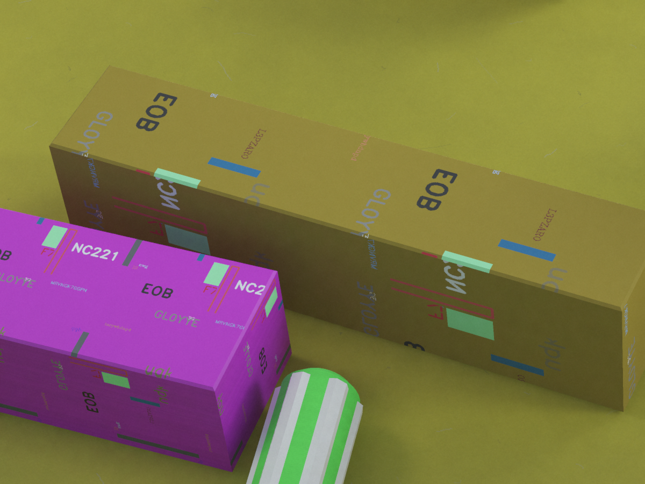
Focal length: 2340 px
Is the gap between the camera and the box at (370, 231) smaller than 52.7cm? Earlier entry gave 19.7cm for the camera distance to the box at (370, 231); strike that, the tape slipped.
no
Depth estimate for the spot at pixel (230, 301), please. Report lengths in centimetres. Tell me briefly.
The depth of the spot at pixel (230, 301) is 68.6cm.
